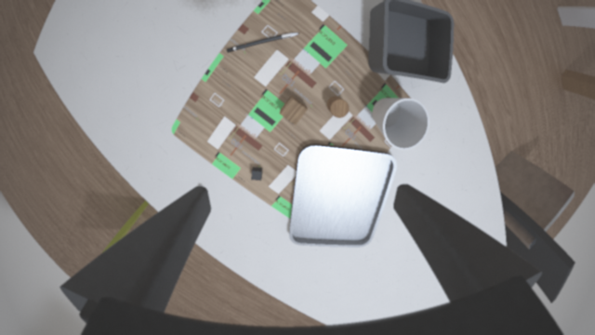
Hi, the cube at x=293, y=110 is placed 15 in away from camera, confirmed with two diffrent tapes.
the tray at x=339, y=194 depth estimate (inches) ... 19
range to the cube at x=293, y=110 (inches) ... 15
